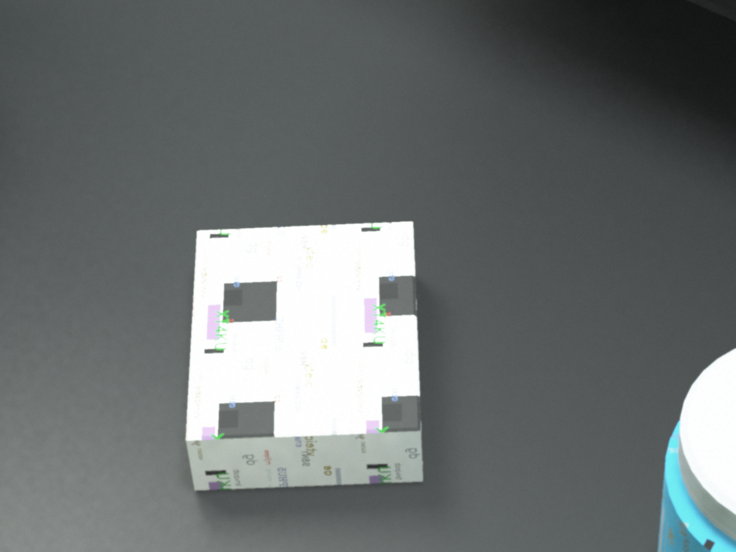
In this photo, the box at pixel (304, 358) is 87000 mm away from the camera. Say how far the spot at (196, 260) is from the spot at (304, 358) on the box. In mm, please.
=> 59 mm.
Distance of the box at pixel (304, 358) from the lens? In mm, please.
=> Roughly 704 mm. The 87000 mm figure must have the wrong number or unit.
